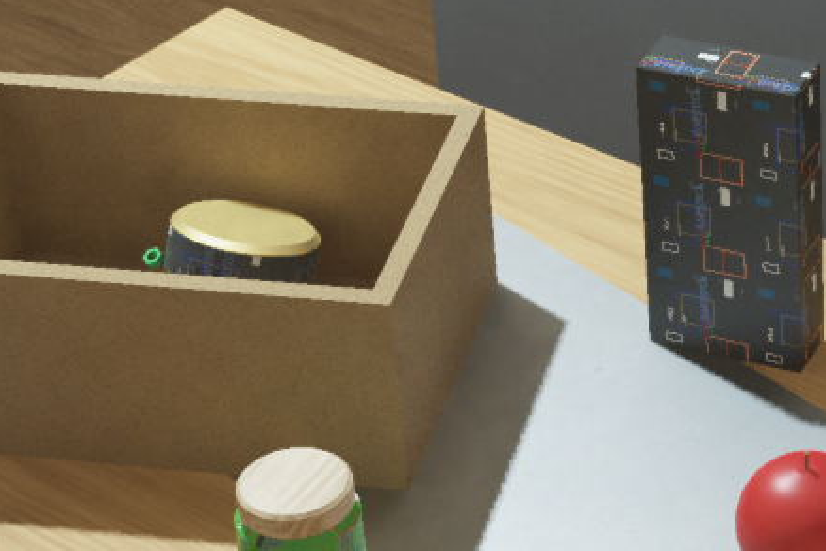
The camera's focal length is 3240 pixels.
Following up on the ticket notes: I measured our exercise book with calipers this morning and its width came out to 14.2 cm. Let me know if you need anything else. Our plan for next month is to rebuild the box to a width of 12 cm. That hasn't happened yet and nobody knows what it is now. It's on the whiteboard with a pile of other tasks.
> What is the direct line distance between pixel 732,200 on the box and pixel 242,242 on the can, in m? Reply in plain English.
About 0.27 m, straight-line.
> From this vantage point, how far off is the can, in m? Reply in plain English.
It's roughly 1.8 m from the lens.
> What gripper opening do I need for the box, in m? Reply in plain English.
Looks like 0.1 m.
